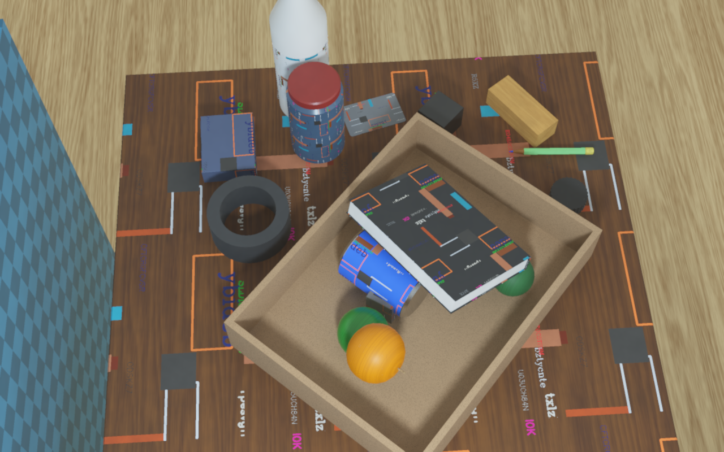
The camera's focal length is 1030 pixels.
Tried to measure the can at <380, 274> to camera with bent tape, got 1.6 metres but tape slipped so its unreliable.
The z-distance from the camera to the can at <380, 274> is 1.31 metres.
